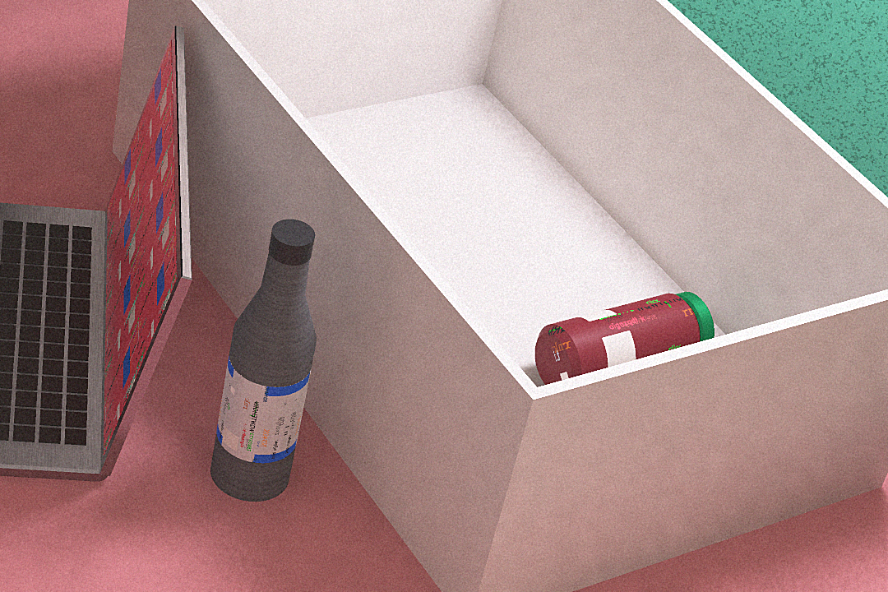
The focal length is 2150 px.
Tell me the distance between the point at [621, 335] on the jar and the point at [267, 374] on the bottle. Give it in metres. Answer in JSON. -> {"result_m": 0.34}
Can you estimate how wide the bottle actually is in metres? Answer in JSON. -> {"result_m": 0.06}
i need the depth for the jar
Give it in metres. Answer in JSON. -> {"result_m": 1.72}
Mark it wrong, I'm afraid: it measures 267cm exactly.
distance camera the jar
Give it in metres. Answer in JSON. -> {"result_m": 2.67}
